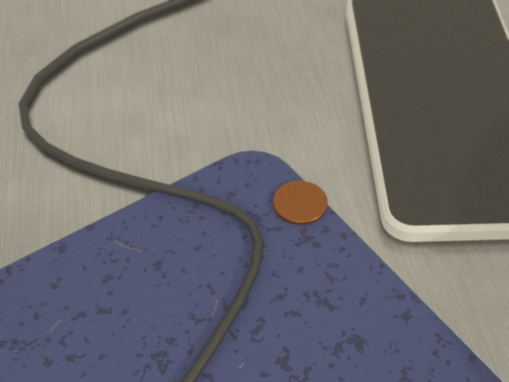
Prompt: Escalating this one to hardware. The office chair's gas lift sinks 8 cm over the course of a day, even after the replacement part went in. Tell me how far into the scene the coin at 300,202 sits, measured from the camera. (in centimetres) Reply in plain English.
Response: 27 cm from the camera.

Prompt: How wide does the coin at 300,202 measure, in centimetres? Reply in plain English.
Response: Approximately 2 cm.

